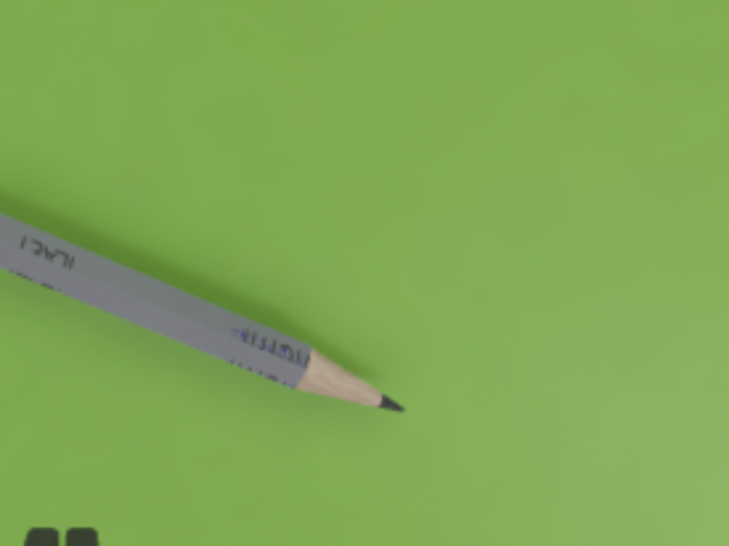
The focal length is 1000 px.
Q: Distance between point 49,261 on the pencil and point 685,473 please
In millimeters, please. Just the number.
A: 149
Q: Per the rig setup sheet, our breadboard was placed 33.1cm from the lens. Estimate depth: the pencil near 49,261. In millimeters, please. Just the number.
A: 173
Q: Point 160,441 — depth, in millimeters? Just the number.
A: 209
